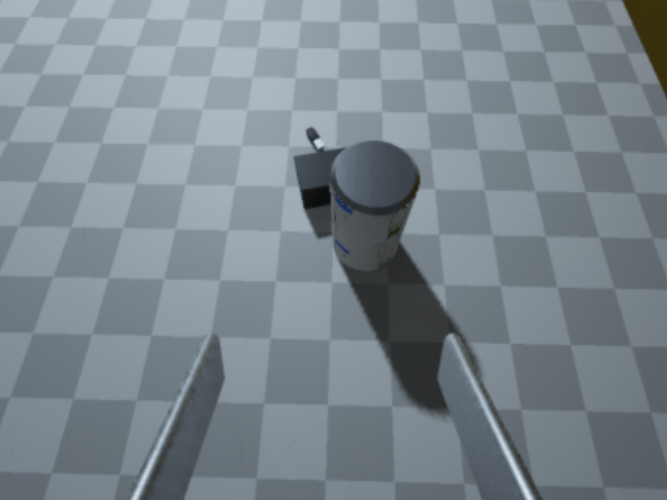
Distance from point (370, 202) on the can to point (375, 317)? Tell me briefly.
They're about 13.4 cm apart.
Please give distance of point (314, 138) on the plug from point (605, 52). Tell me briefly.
Just about 41.6 cm.
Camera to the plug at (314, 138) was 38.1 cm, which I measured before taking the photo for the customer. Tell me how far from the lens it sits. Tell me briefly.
38.1 cm.
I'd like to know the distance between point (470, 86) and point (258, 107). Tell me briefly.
24.8 cm
